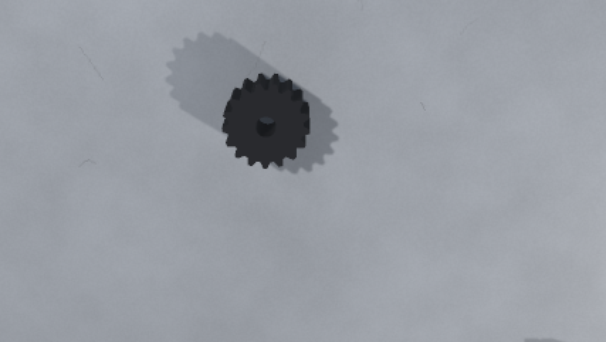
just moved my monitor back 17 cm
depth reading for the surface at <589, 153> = 26.1 cm
